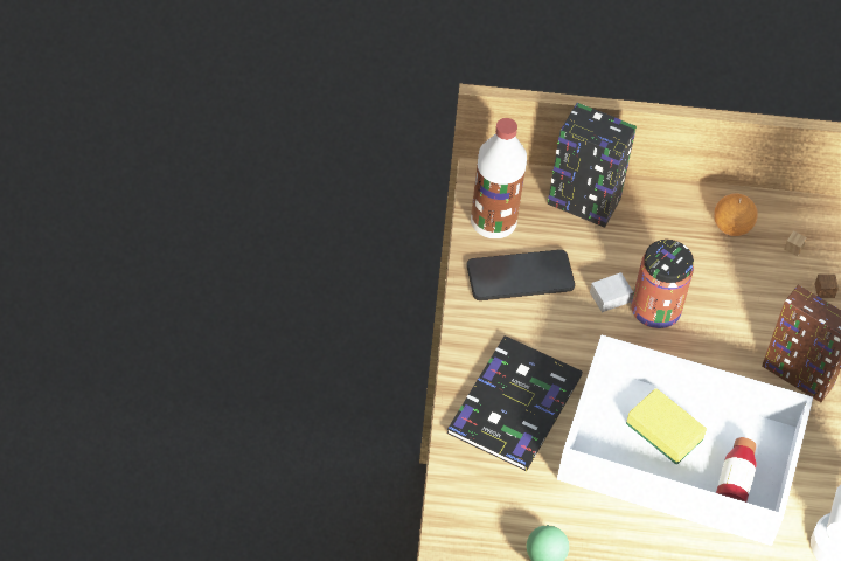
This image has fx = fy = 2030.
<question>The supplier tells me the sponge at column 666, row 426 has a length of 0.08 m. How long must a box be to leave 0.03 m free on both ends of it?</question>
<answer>It works out to 0.14 m.</answer>
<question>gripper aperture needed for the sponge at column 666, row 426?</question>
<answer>0.05 m</answer>
